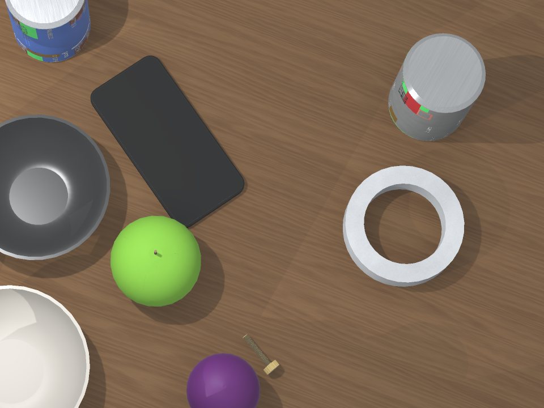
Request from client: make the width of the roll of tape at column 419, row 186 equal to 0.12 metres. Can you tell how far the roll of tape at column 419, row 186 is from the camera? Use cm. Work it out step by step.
True span ≈ 11.4 cm
Edge pixels: (360, 268), (445, 183)
Span in the image = sqrt((445 - 360)^2 + (268 - 183)^2) = 120 px
Focal length ≈ 1710 px
Distance from the camera = focal length * true span / span in the image = 1710 * 11.4 / 120 = 162.4 cm
